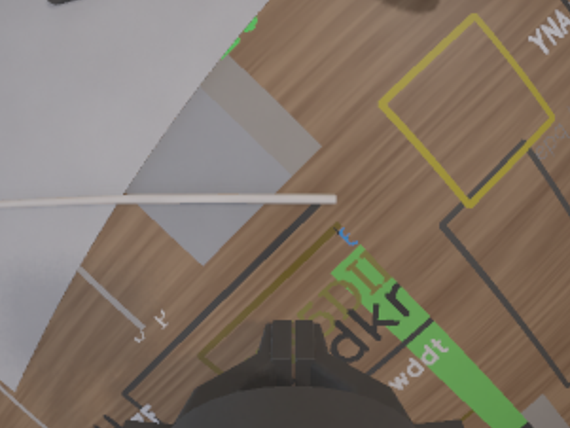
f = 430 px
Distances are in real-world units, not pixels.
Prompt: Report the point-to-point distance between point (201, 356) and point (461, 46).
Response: 17.7 cm

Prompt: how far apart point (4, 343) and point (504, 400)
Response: 26.8 cm

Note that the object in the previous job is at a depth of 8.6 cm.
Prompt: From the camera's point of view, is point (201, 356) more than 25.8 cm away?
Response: no

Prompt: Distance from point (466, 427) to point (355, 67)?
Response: 18.8 cm

